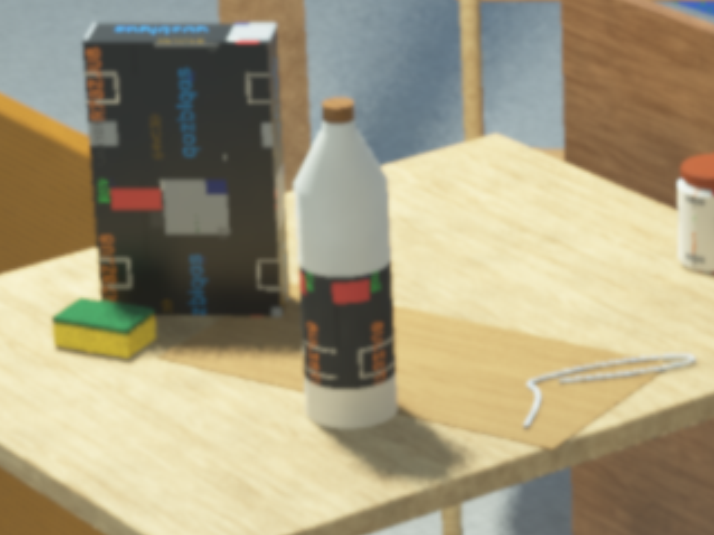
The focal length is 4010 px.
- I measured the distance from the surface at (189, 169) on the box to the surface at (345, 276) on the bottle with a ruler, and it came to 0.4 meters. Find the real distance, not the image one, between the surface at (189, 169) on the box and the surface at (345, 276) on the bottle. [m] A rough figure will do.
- 0.4 meters
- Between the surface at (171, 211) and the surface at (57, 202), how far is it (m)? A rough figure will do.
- 1.4 meters
